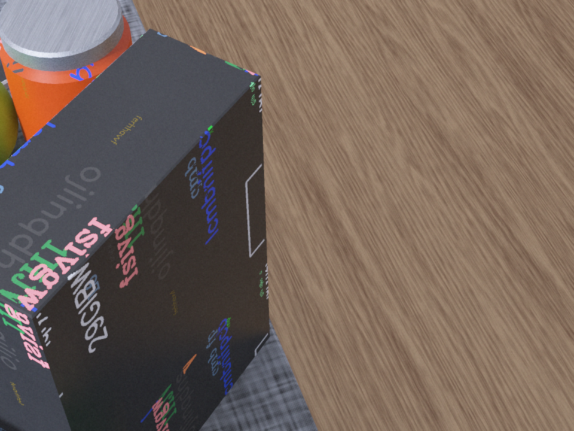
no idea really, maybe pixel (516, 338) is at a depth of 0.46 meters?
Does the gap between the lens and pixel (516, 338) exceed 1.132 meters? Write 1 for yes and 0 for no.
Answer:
1
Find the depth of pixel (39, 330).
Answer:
0.384 meters
